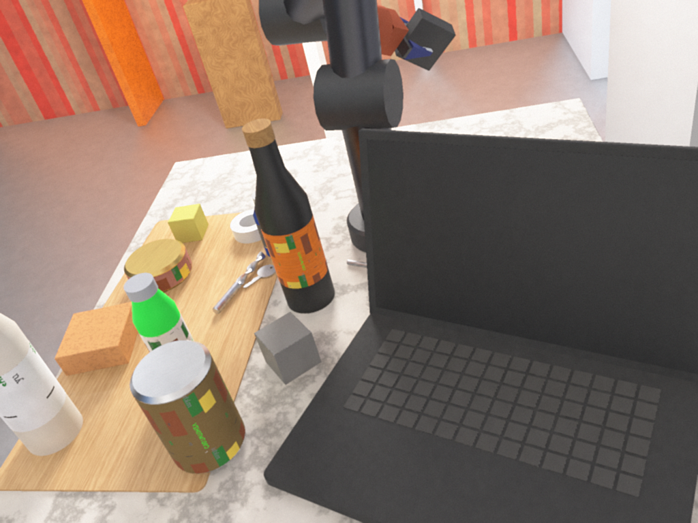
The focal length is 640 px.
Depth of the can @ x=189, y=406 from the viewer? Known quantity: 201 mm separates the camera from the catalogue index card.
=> Roughly 542 mm.
